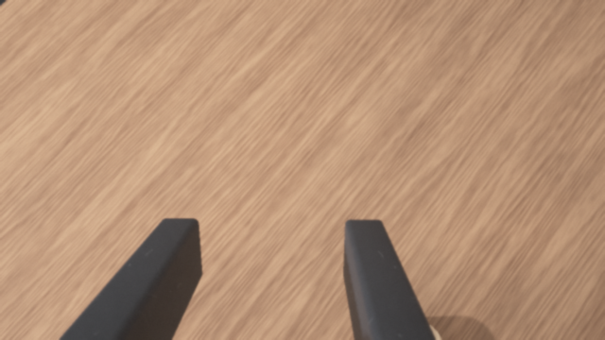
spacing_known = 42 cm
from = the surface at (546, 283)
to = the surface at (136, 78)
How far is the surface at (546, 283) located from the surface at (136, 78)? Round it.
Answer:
42 cm.
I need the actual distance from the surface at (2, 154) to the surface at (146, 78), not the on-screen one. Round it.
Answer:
Roughly 17 cm.
